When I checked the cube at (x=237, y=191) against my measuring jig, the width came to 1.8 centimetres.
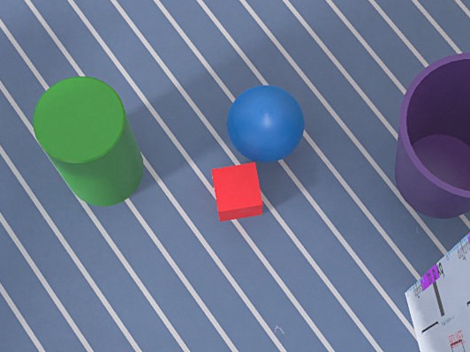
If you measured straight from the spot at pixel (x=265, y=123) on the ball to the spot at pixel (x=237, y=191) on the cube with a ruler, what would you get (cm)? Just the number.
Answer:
3.1
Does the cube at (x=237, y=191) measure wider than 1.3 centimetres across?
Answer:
yep
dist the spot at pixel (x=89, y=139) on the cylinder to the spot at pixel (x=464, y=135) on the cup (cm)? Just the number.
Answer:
16.5
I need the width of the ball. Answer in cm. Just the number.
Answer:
3.3
